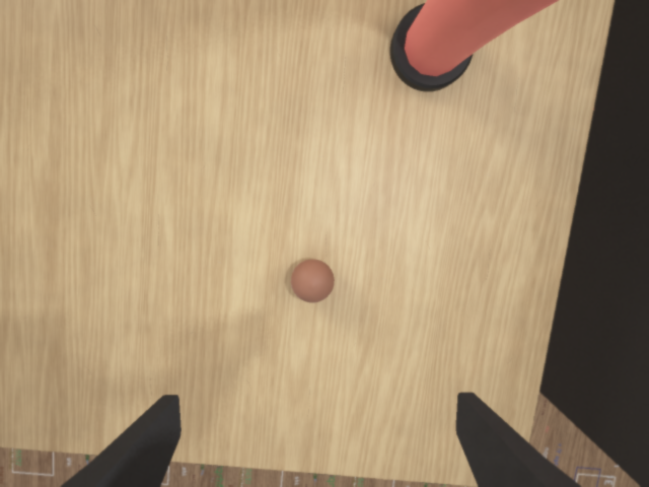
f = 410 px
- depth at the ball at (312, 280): 45.4 centimetres
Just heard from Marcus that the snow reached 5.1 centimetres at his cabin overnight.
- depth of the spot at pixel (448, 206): 49.6 centimetres
